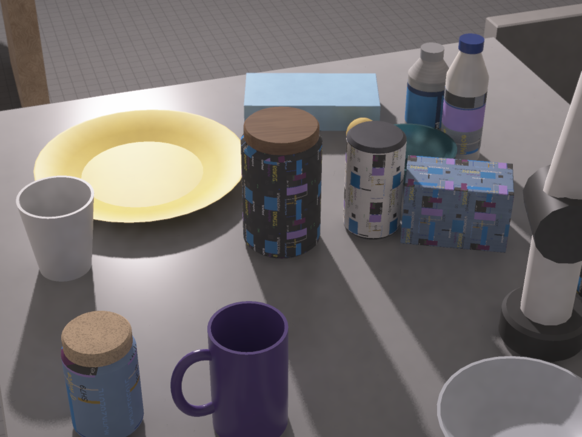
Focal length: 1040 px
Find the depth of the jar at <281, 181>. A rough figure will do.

1.09 m

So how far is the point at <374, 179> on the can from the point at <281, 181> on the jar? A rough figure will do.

0.11 m

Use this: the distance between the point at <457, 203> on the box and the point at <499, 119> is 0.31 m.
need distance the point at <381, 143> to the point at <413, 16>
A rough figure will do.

2.28 m

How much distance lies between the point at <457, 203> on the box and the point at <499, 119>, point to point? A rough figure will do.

0.31 m

